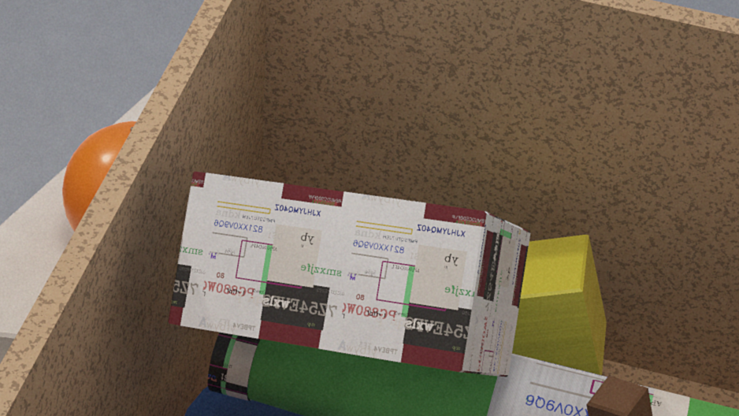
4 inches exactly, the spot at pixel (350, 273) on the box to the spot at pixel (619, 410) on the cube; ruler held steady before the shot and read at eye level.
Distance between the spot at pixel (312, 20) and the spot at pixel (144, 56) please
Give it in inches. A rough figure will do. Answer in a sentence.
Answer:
A straight line from the spot at pixel (312, 20) to the spot at pixel (144, 56) would be 46 inches long.
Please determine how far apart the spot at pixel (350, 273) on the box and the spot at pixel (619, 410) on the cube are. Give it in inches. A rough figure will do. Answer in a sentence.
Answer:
Measured point to point, the spot at pixel (350, 273) on the box and the spot at pixel (619, 410) on the cube are 4 inches apart.
